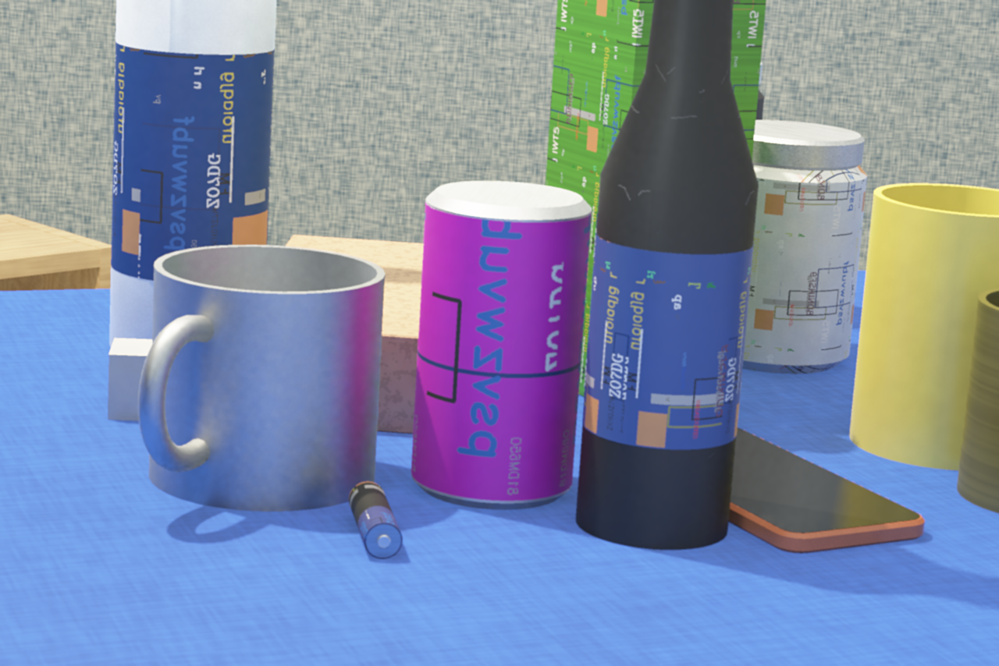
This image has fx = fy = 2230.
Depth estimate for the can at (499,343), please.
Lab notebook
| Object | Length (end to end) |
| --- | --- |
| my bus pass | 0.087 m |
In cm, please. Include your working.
True size ≈ 13.2 cm
Edge pixels: (488, 509), (510, 182)
Size in pixels = √((510 − 488)² + (509 − 182)²) = 328 px
Distance = focal length × true size ÷ size in pixels = 2230 × 13.2 ÷ 328 = 89.7 cm
